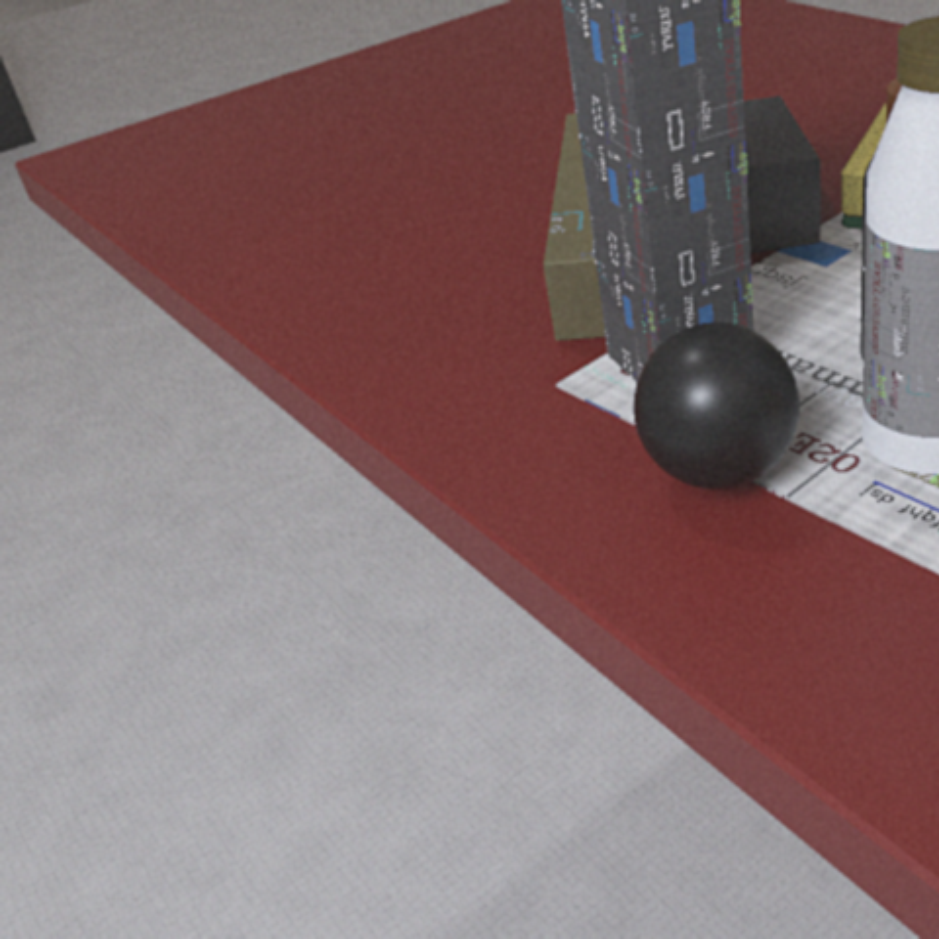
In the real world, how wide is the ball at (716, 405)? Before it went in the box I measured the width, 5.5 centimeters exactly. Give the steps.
Physical size = 5.5 cm (your figure)
Answer: 5.5 cm
